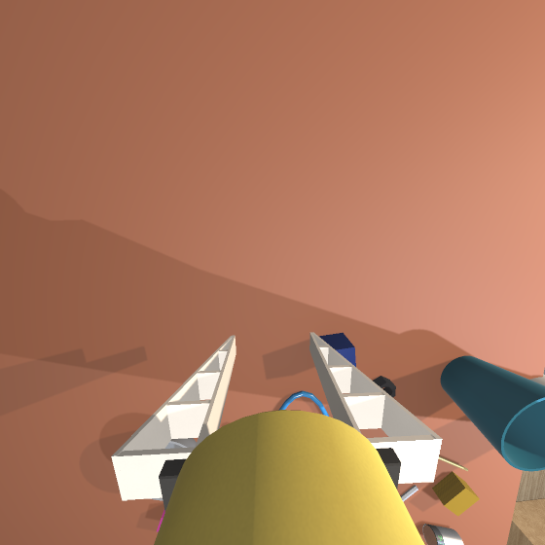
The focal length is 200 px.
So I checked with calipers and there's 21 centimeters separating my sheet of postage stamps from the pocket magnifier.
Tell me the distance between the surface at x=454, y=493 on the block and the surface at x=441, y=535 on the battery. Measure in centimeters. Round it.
9
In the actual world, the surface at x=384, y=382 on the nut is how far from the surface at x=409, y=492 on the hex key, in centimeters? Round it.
22
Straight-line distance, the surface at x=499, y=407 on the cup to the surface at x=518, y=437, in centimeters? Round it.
8
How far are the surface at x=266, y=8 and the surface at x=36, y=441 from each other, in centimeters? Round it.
58
